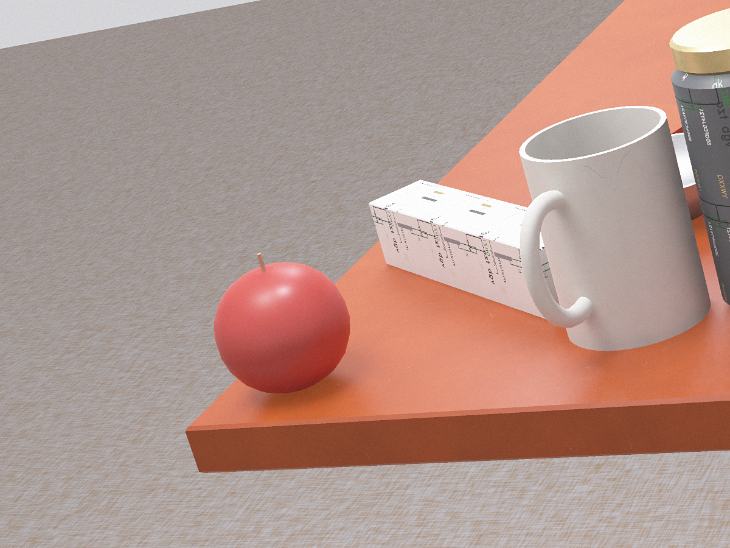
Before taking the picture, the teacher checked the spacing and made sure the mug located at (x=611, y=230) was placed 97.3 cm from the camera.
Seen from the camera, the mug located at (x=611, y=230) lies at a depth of 97.3 cm.
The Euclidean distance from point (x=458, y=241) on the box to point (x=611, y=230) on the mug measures 16.5 cm.
